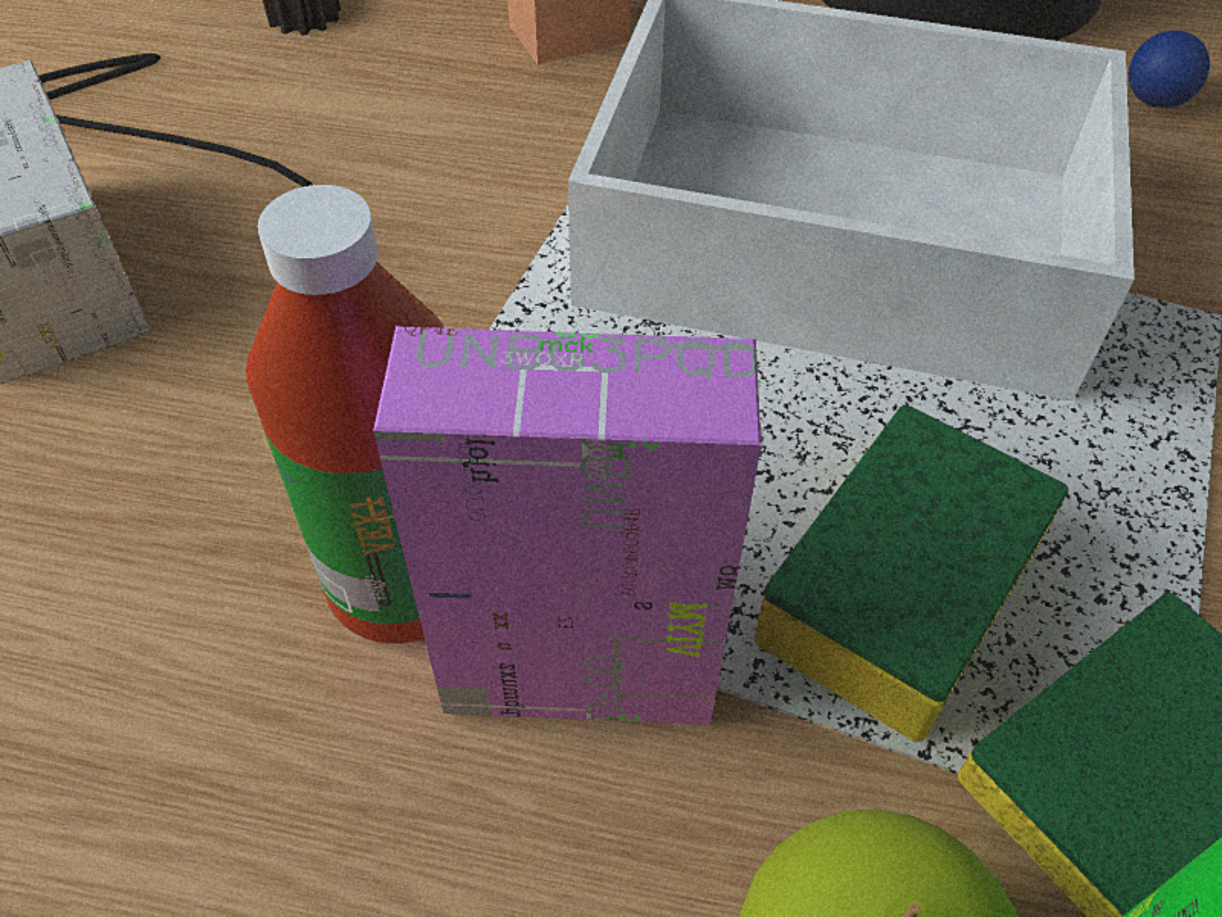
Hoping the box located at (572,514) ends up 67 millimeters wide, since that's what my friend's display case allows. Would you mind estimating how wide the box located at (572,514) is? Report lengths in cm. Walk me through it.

Depth ≈ 31.0 cm
Edges: (396, 519), (744, 532)
Apparent size = √((744 − 396)² + (532 − 519)²) = 348 px
Focal length ≈ 1130 px
Actual size = depth × apparent size / focal length = 31.0 × 348 / 1130 = 9.5 cm
